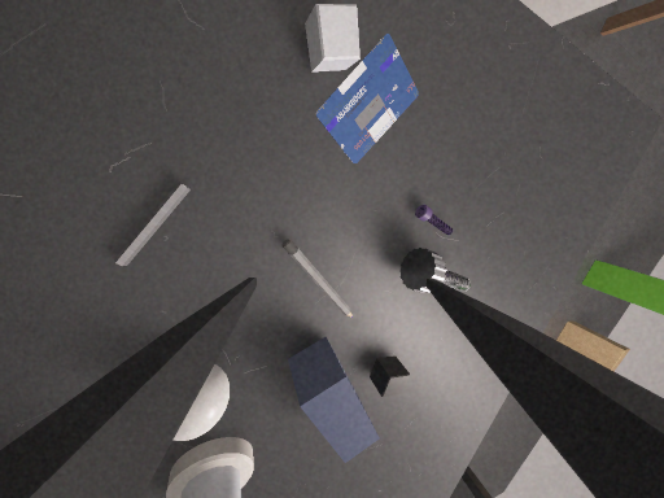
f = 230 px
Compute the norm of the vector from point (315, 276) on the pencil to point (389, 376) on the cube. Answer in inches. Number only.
6.8

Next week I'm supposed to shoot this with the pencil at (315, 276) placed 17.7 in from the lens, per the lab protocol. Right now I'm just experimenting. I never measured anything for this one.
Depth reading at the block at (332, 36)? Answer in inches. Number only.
5.8

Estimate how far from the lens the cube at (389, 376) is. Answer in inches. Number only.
11.6

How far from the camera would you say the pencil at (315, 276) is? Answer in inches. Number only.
9

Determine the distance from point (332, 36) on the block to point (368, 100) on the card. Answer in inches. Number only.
2.3

